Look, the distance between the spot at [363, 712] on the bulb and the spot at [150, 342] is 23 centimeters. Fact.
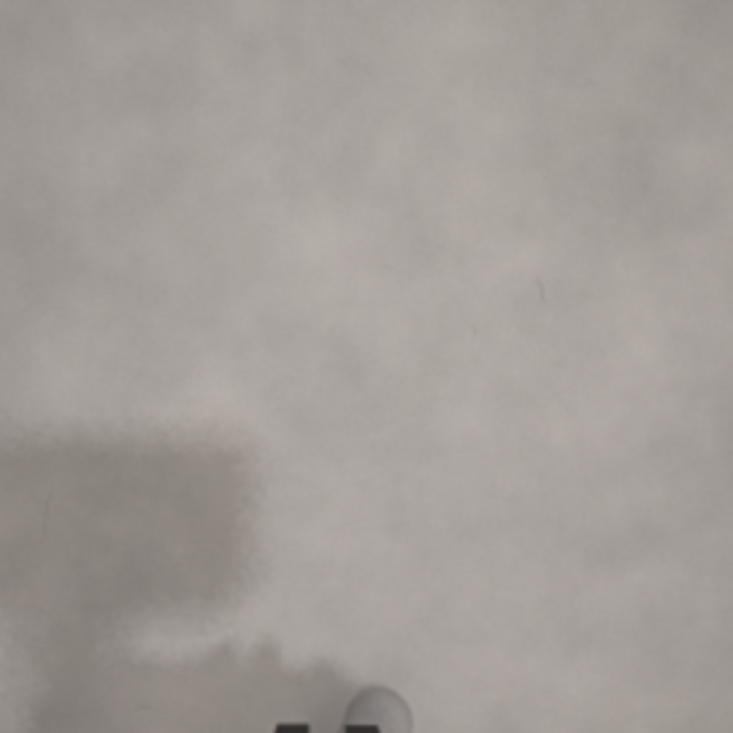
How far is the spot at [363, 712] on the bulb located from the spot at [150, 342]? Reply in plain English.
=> The Euclidean distance from the spot at [363, 712] on the bulb to the spot at [150, 342] measures 23 centimeters.
